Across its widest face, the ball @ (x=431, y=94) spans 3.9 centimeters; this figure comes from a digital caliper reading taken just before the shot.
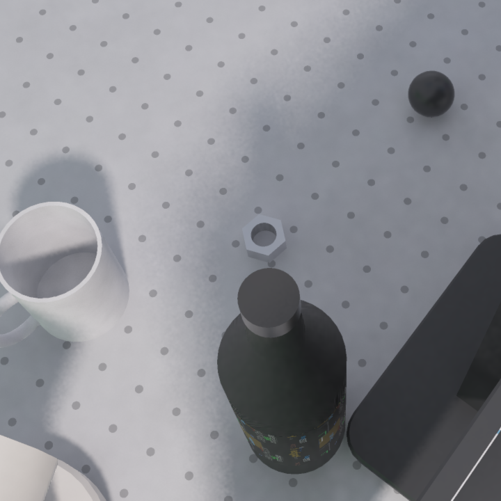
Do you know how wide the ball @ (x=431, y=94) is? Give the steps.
True size = 3.9 cm (from the question)
No estimate is needed, so the answer is 3.9 cm.
